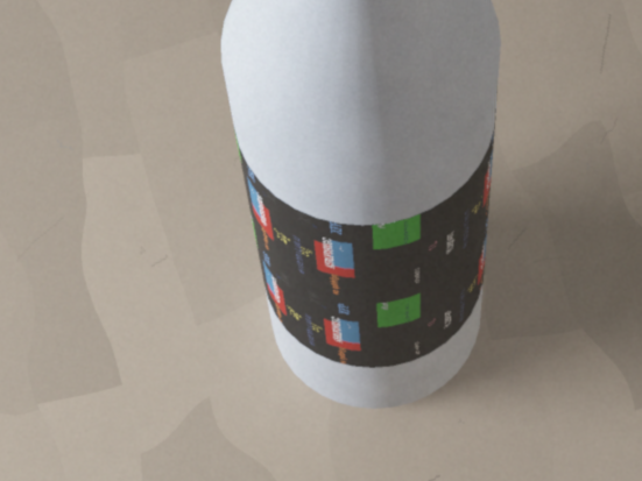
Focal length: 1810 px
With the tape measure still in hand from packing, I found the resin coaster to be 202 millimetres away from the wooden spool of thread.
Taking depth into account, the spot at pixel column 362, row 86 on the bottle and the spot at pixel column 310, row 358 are 179 millimetres apart.
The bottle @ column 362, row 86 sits 456 millimetres from the camera.
